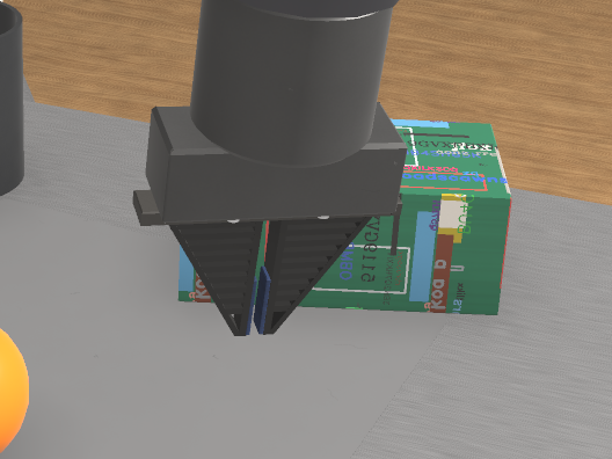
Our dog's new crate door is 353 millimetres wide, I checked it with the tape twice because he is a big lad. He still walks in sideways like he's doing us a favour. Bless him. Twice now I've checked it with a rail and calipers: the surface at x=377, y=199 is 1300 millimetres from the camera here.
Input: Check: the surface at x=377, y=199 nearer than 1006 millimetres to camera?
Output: No.
